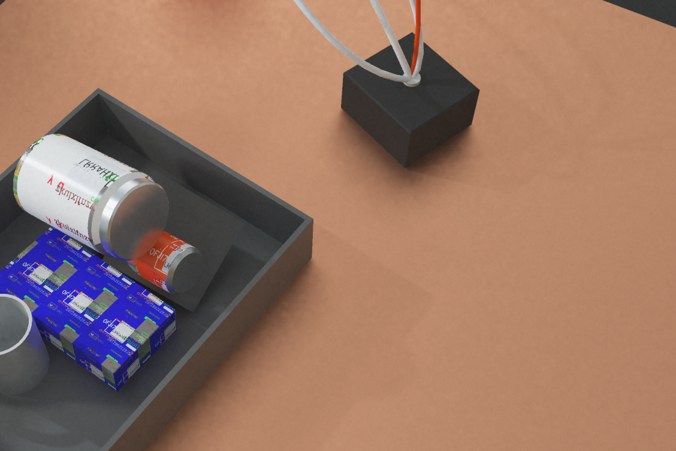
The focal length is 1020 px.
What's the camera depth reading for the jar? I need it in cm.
97 centimeters.
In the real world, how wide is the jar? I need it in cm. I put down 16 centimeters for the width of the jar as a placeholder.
8.6 centimeters.
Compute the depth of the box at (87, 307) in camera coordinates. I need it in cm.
102.7 centimeters.
